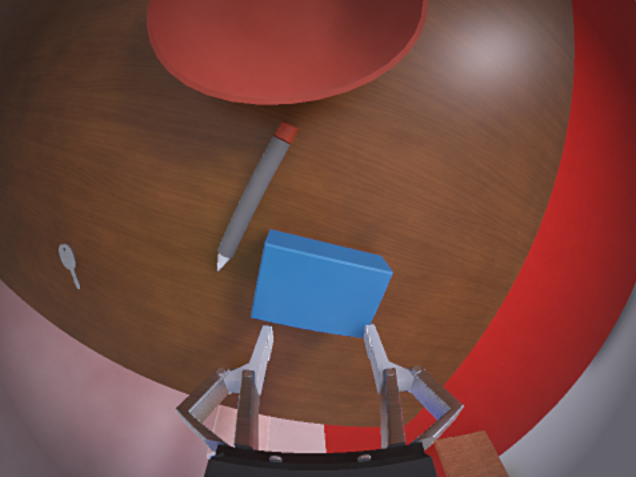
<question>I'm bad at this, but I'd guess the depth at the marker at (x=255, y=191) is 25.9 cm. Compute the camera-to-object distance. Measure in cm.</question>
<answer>about 14.3 cm</answer>
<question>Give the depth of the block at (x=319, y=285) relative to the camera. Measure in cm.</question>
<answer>about 14.7 cm</answer>
